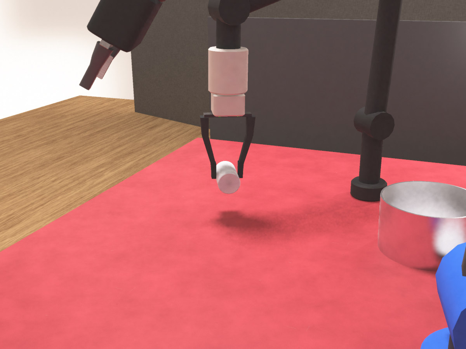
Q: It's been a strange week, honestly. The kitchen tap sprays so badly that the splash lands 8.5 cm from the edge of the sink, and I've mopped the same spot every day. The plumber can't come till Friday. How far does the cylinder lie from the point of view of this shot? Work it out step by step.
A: Real size ~ 4.1 cm
Opposite edges: (216, 180), (237, 174)
Size in pixels = sqrt((237 - 216)**2 + (180 - 174)**2) = 22 px
Focal length ~ 560 px
Depth = focal length * real size / size in pixels = 560 * 4.1 / 22 = 104.4 cm
